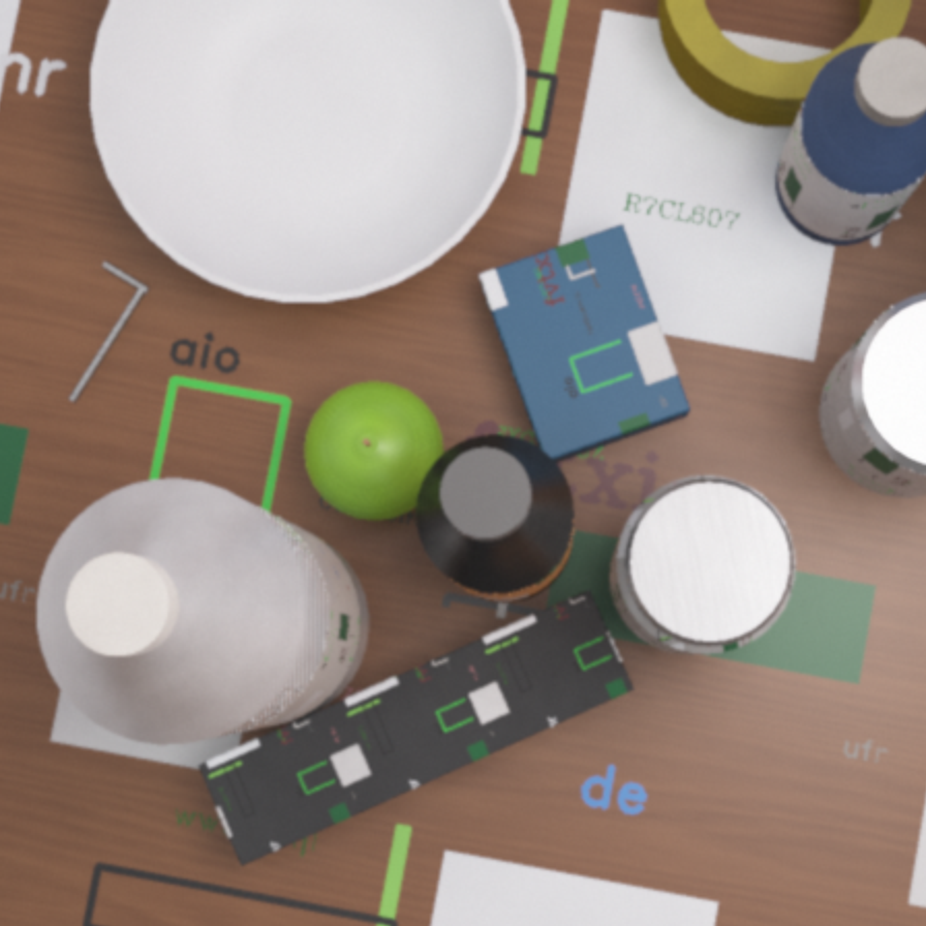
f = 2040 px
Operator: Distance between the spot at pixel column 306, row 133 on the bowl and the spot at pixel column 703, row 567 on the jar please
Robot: About 297 millimetres, straight-line.
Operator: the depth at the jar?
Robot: That's 764 millimetres.
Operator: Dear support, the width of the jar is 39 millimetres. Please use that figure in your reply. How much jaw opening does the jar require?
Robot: According to the information above, 39 millimetres.
